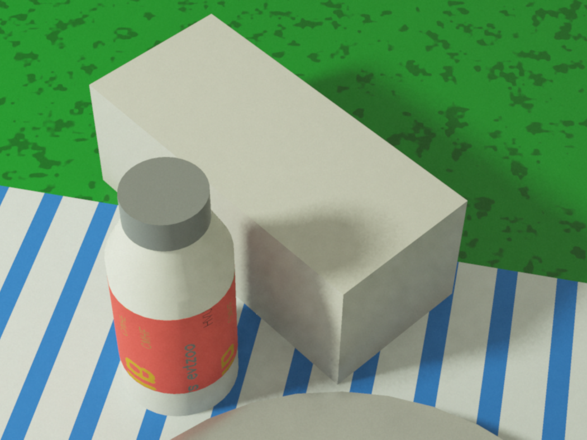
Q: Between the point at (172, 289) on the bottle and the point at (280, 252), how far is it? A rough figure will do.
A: 6 centimetres
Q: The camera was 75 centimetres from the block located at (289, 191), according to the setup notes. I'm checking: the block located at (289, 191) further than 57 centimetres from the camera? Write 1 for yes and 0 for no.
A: 1
